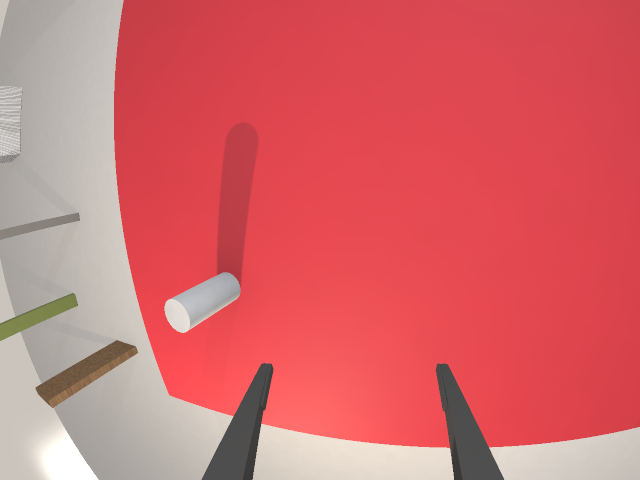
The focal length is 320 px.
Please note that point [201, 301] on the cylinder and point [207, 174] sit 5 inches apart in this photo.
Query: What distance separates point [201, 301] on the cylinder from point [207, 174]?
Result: 5 inches
